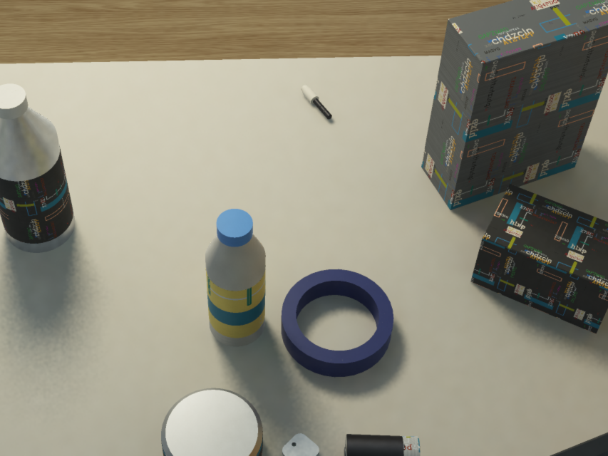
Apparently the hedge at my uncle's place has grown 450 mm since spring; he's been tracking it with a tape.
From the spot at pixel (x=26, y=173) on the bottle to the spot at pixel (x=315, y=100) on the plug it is 348 mm.
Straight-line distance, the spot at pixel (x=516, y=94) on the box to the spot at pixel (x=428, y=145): 131 mm.
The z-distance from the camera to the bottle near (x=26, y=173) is 979 mm.
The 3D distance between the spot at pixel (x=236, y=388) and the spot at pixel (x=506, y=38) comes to 392 mm.
